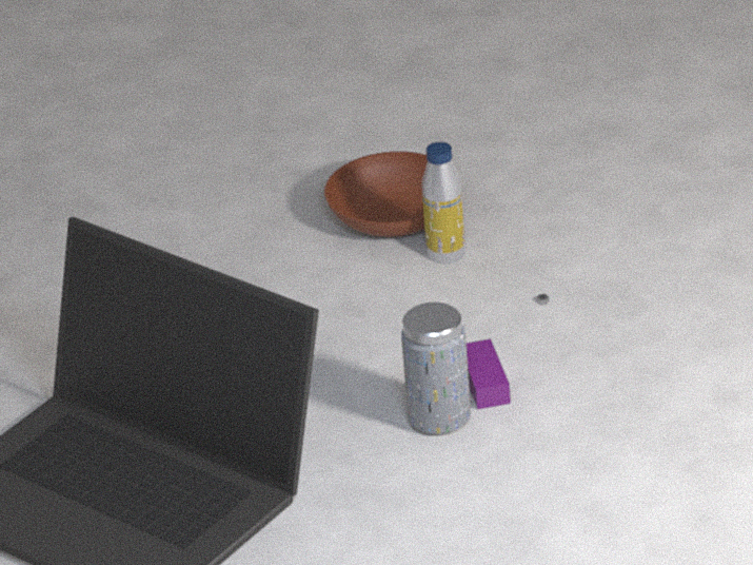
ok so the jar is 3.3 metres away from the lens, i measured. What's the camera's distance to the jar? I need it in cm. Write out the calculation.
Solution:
Distance = 330.0 cm, as given
No estimate is needed, so the answer is 330.0 cm.
